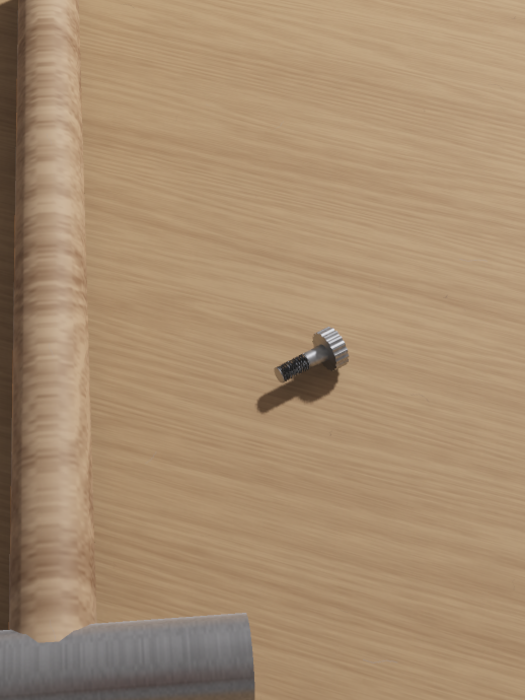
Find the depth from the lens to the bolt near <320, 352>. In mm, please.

about 413 millimetres

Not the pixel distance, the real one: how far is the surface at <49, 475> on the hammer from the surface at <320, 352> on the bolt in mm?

about 104 millimetres

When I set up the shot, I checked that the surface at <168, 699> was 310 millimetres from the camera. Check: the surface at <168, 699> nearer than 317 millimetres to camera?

yes

